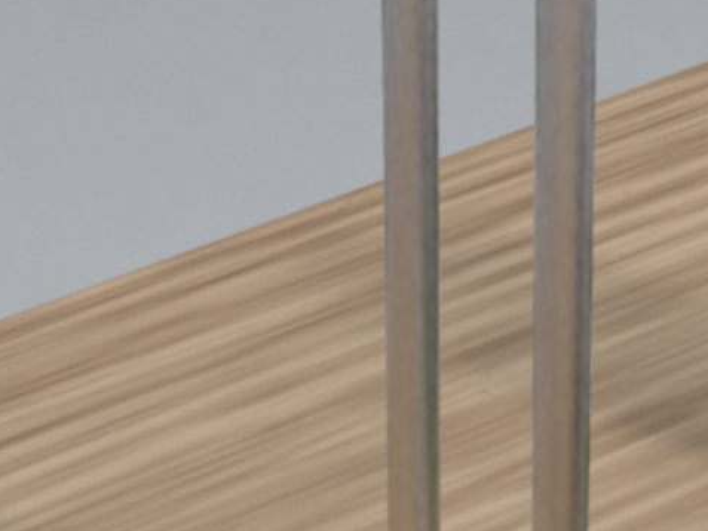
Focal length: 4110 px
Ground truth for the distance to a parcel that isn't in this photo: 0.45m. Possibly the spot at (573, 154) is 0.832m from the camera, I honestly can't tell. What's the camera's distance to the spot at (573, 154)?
roughly 0.806m
